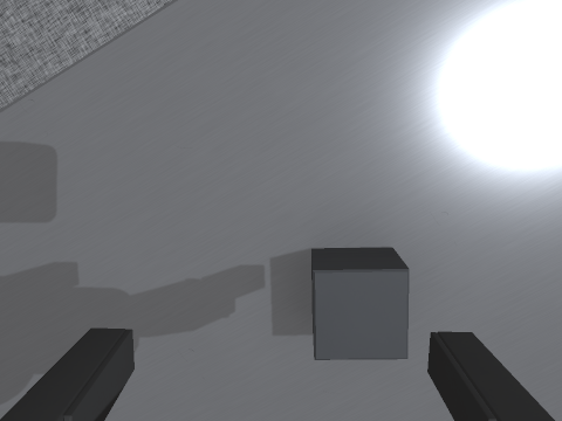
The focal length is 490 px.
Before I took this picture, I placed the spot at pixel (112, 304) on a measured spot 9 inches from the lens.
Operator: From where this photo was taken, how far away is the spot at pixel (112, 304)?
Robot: 9 inches
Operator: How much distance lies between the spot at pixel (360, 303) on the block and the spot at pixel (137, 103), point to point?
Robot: 5 inches
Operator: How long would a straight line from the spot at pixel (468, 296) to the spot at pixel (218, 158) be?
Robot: 5 inches
